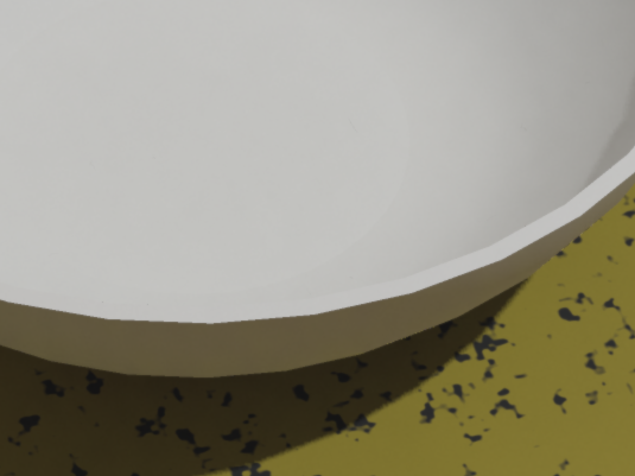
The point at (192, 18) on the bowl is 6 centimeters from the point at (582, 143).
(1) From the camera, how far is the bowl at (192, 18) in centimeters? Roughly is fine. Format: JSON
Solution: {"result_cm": 67}
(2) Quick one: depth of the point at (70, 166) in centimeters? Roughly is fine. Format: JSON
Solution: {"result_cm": 65}
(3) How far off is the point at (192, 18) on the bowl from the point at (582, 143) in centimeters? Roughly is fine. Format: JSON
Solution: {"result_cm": 6}
